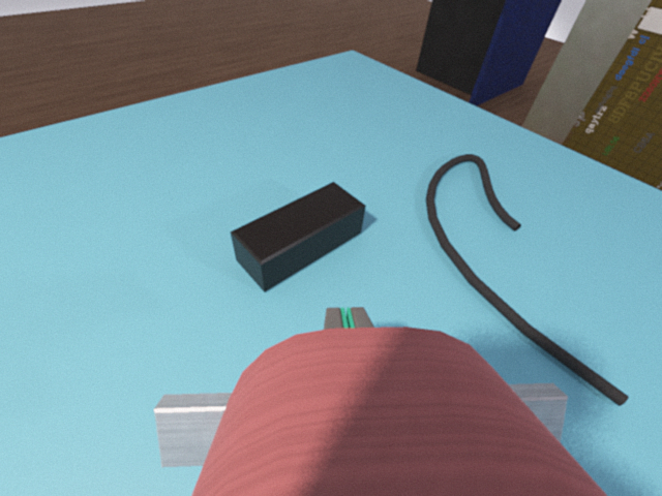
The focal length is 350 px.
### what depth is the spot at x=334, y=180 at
Seen from the camera, the spot at x=334, y=180 lies at a depth of 11.3 inches.

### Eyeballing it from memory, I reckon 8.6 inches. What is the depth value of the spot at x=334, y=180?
Measured from the camera, the spot at x=334, y=180 is 11.3 inches away.

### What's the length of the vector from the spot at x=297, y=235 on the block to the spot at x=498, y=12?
The straight-line distance between the spot at x=297, y=235 on the block and the spot at x=498, y=12 is 107.9 inches.

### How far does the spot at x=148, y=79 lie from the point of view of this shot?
The distance from the camera to the spot at x=148, y=79 is 95.7 inches.

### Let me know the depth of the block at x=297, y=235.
The distance between the lens and the block at x=297, y=235 is 8 inches.

